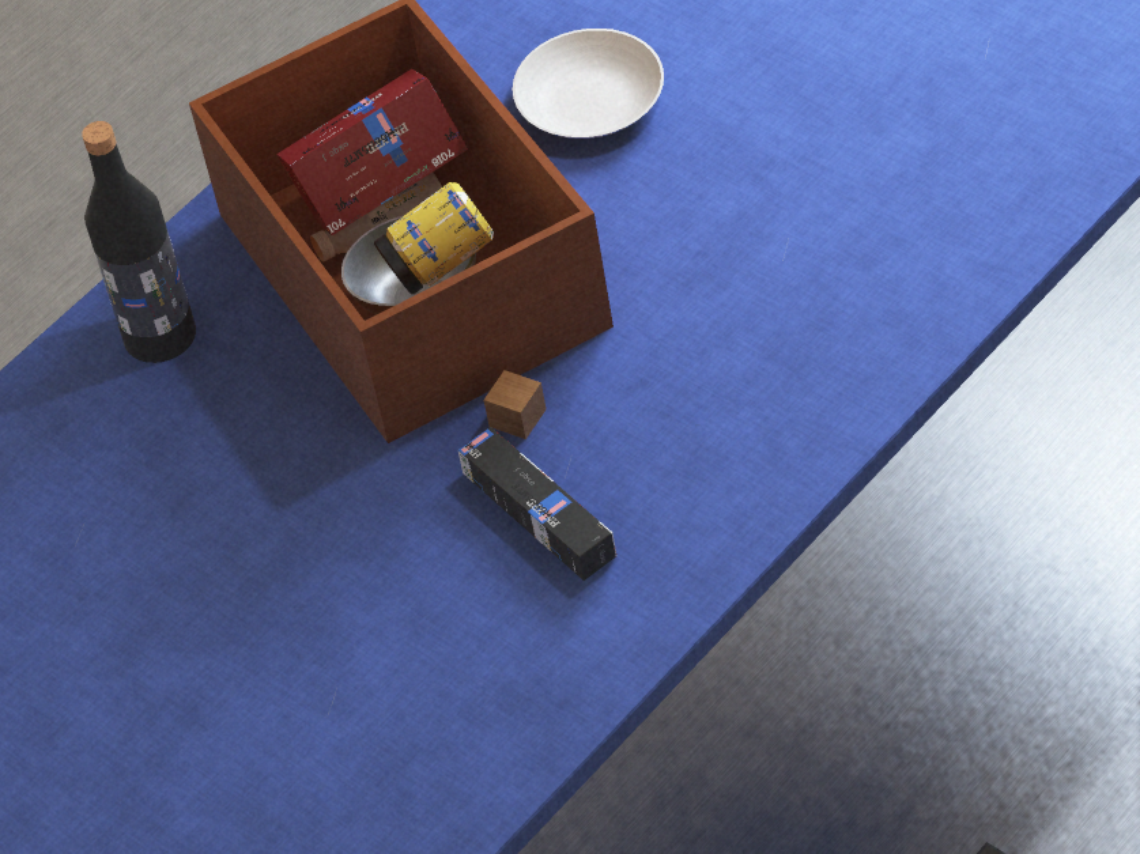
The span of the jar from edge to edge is 0.07 meters.
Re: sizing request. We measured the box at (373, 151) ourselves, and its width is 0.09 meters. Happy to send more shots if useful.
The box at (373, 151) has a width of 0.09 meters.
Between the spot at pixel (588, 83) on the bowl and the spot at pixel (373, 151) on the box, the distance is 0.28 meters.
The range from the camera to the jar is 3.33 meters.
